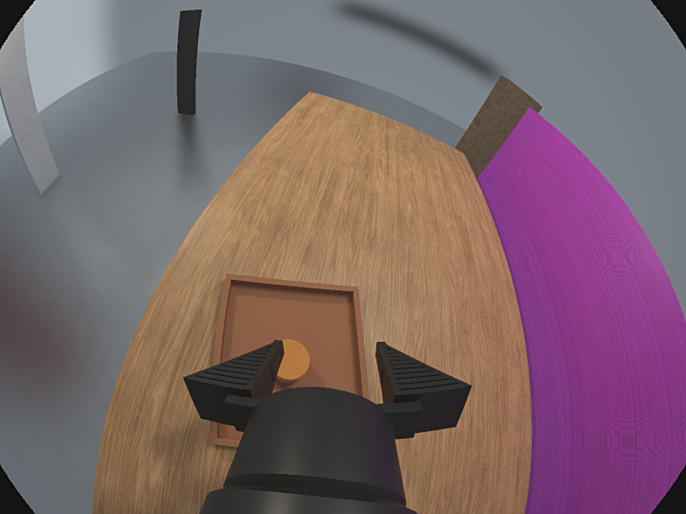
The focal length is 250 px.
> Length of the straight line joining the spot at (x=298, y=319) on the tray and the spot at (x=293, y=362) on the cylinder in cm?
6 cm
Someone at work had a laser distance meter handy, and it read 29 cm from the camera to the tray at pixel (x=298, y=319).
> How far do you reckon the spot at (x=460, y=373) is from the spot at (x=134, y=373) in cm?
42 cm
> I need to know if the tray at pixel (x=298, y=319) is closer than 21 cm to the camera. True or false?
false
